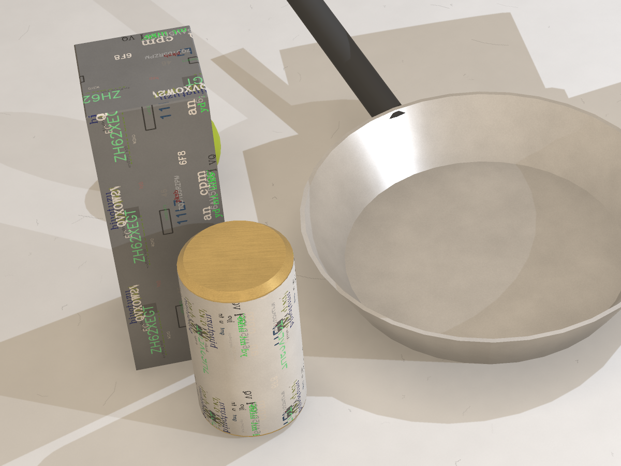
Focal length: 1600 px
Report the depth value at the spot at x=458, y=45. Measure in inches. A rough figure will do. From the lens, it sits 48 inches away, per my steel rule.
48 inches
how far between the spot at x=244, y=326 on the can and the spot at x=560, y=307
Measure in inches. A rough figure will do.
9 inches
